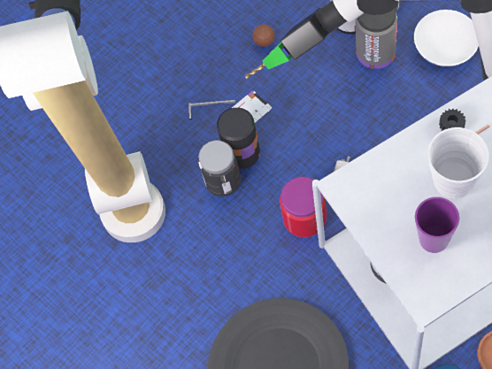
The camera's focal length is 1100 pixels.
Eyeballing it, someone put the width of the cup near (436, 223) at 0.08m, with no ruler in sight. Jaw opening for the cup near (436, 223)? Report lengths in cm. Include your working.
Distance from the camera ~ 164.2 cm
Edge pixels: (416, 224), (457, 224)
Size in the image = 457 - 416 = 41 px
Real size = distance from the camera * size in the image / focal length = 164.2 * 41 / 1100 = 6.1 cm
